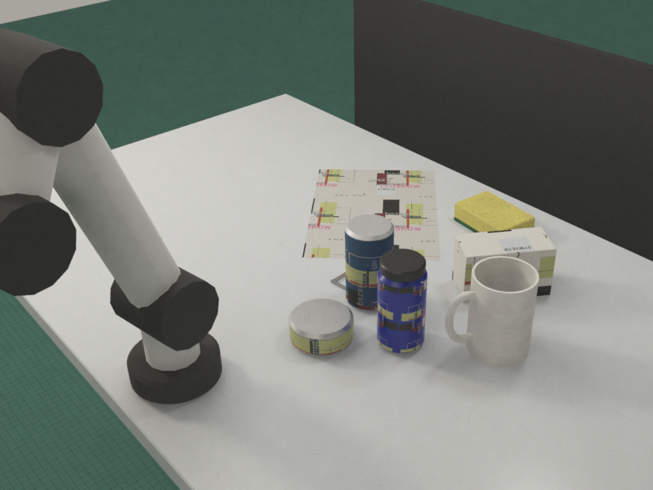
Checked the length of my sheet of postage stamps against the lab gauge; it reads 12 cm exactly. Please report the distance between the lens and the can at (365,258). 106.9 cm
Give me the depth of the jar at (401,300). 99.1 cm
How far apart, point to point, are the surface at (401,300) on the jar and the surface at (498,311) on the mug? 11.6 cm
